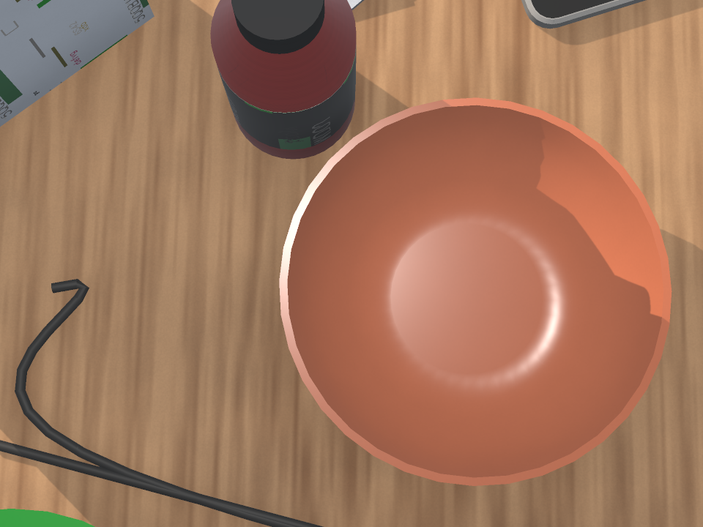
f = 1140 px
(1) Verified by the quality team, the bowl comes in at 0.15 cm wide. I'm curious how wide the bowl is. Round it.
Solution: About 0.15 m, going by the photo. Is 0.15 cm a typo?
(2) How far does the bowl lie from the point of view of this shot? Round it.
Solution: 0.46 m
